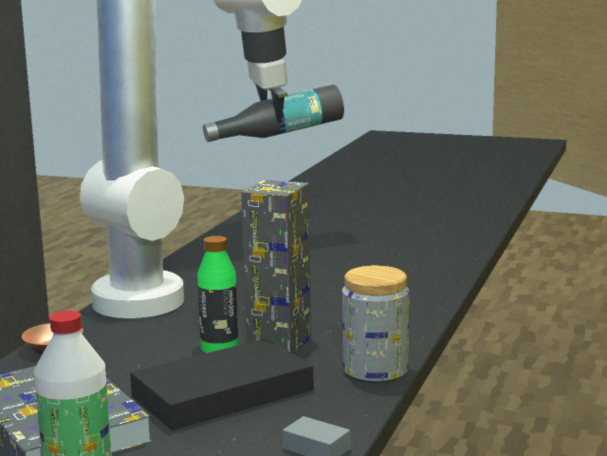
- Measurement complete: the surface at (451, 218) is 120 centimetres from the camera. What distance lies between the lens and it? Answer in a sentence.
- The range from the camera to the surface at (451, 218) is 120 centimetres.
